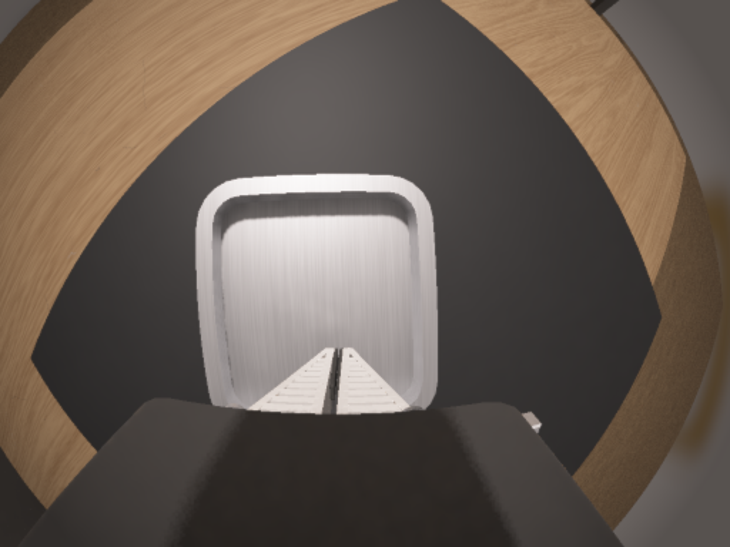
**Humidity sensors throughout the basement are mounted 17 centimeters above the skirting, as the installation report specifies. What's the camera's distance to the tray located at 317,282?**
12.6 centimeters.

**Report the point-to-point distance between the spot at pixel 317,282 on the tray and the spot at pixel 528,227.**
12.2 centimeters.

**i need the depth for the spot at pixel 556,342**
15.3 centimeters.

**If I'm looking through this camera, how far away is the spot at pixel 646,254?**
17.8 centimeters.

